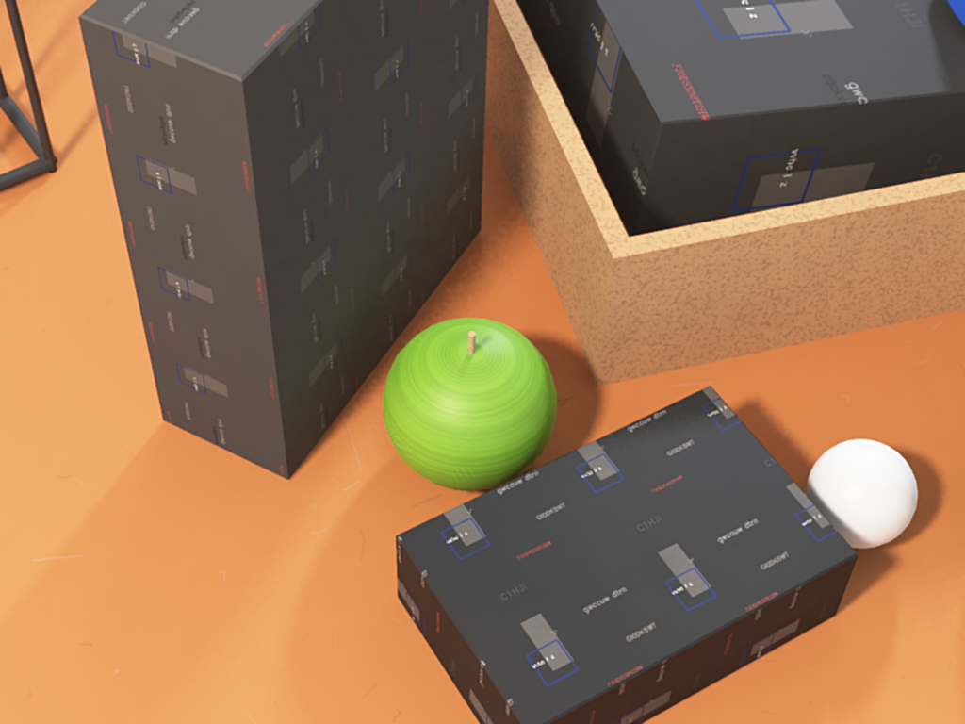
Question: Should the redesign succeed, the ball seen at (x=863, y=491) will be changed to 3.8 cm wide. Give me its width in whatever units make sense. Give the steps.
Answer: Distance ≈ 57.7 cm
Opposite edges: (829, 522), (902, 458)
Size in the image = √((902 − 829)² + (522 − 458)²) = 97 px
Focal length ≈ 1600 px
Physical size = distance × size in the image / focal length = 57.7 × 97 / 1600 = 3.5 cm
